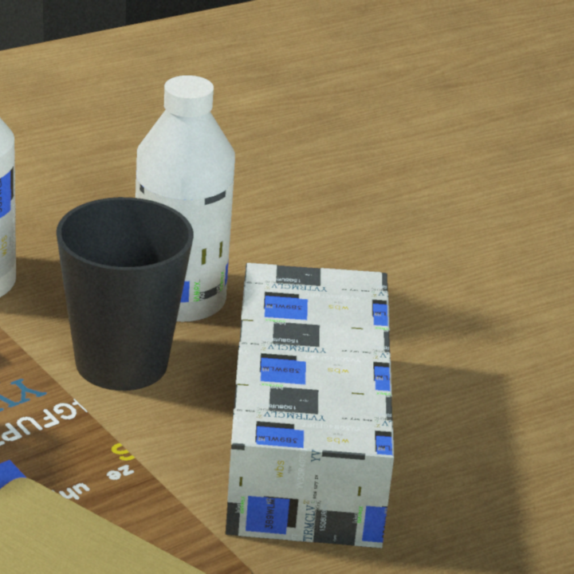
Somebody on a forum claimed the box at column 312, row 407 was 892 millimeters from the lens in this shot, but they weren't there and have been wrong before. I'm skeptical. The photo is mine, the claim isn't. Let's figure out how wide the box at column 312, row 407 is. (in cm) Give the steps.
Depth ~ 102.3 cm
Edges: (235, 399), (391, 411)
Size in pixels = sqrt((391 - 235)**2 + (411 - 399)**2) = 156 px
Focal length ~ 1860 px
Physical size = depth * size in pixels / focal length = 102.3 * 156 / 1860 = 8.6 cm
